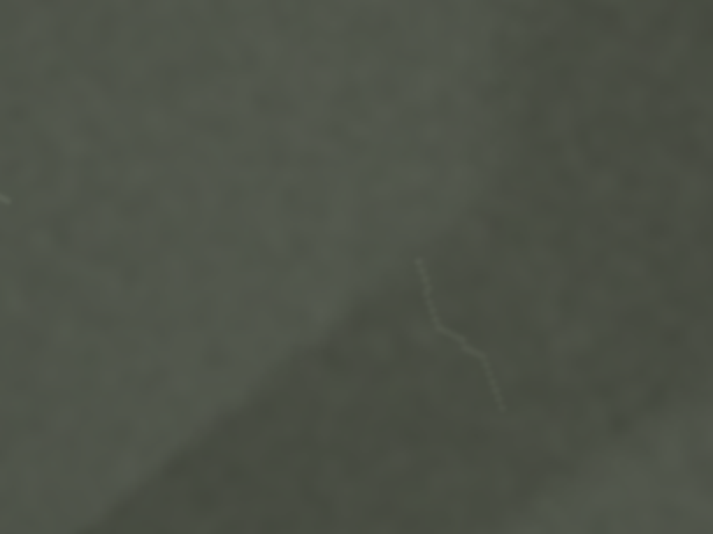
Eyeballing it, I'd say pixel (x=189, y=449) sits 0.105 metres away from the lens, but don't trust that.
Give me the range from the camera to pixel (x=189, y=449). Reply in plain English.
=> Depth: 0.079 metres.
